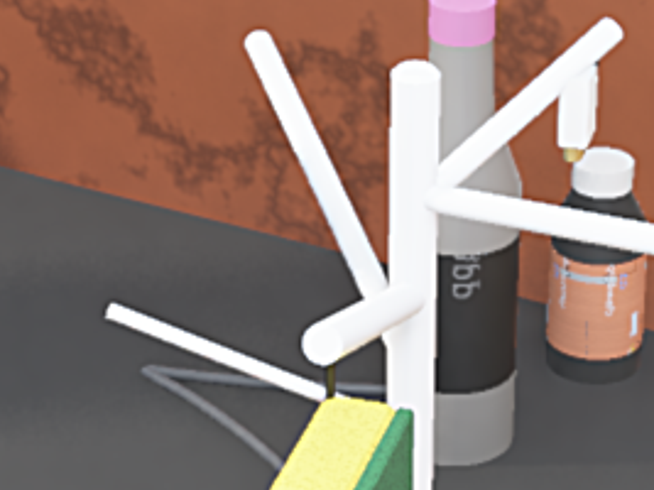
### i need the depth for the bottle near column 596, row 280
134.3 centimeters

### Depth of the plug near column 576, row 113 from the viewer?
99.4 centimeters

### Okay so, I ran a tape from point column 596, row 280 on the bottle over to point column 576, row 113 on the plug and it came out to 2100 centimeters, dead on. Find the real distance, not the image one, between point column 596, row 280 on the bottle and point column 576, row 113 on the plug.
Roughly 35.8 centimeters. The 2100 centimeters figure must have the wrong number or unit.

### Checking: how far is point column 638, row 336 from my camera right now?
137.1 centimeters

